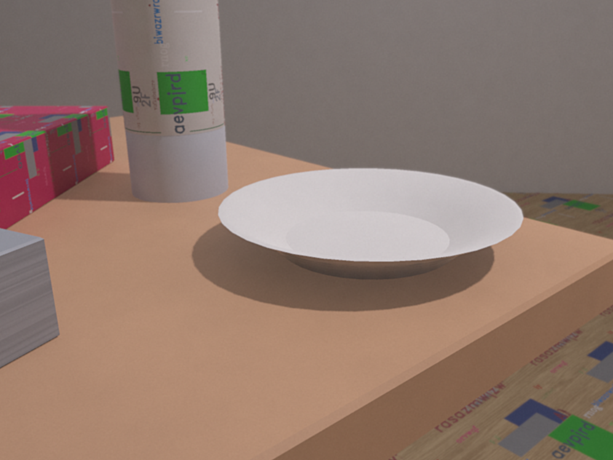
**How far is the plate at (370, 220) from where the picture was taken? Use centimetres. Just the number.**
32.2

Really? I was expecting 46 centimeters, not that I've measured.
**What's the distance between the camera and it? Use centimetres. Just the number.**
32.2

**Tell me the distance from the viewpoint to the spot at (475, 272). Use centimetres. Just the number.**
26.8

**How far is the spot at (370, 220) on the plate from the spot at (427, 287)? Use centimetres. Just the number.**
7.5

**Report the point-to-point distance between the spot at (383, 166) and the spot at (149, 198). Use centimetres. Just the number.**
275.5

